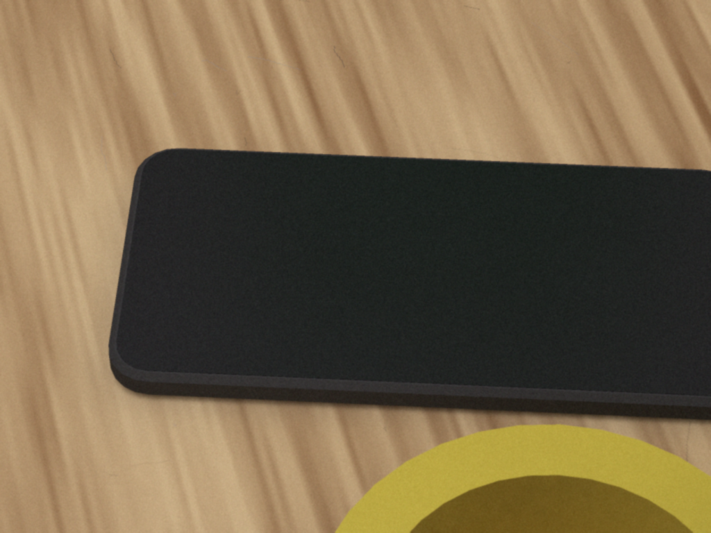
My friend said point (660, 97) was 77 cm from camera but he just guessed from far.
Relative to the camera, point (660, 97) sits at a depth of 62 cm.
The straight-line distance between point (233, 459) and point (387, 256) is 6 cm.
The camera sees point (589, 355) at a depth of 55 cm.
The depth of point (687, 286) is 57 cm.
